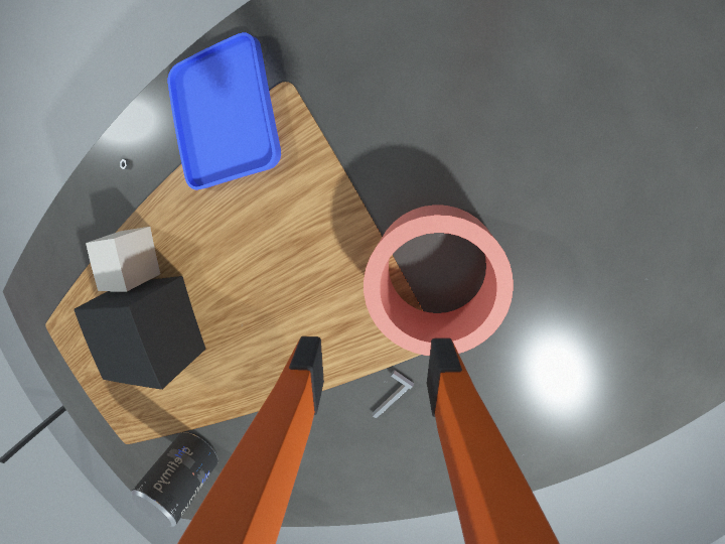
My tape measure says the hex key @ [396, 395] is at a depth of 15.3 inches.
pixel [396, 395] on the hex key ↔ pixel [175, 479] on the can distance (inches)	14.3
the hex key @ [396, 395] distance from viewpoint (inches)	15.3
